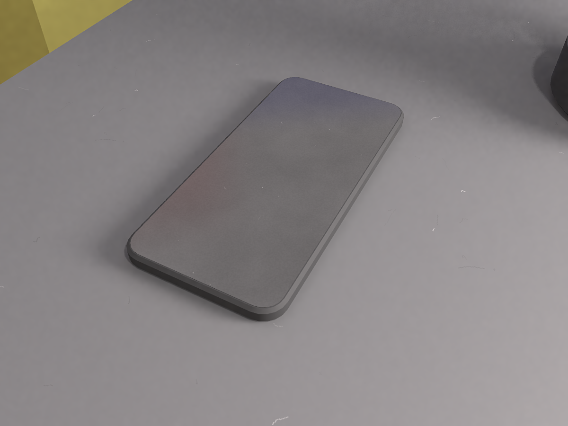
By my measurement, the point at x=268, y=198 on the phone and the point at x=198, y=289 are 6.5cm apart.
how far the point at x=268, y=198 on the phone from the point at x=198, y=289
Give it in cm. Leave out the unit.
6.5
